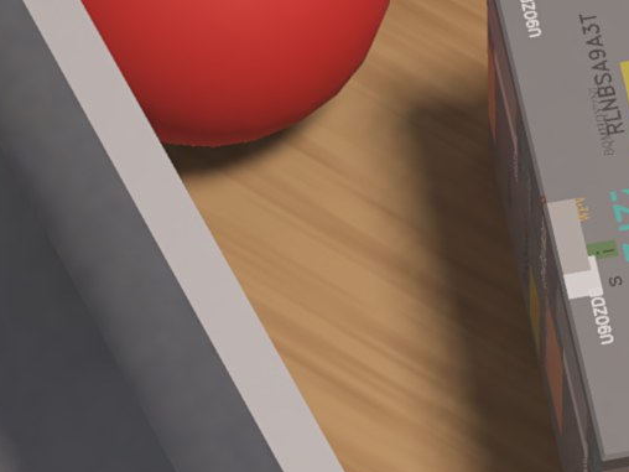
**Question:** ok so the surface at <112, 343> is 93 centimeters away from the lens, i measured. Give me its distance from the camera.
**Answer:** 93 centimeters.

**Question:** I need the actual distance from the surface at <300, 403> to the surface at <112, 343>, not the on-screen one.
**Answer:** 13.7 centimeters.

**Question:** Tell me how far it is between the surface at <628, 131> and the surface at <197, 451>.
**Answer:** 10.7 centimeters.

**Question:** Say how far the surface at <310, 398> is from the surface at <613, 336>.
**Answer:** 10.1 centimeters.

